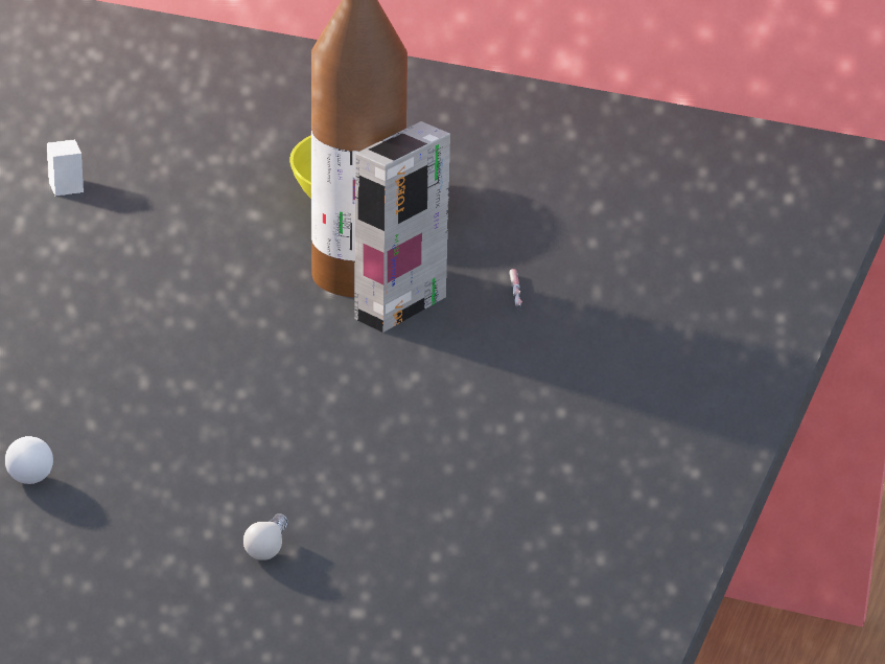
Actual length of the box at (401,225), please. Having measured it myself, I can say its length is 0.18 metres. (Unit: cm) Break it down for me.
True span = 18.0 cm (given)
No estimate is needed, so the answer is 18.0 cm.
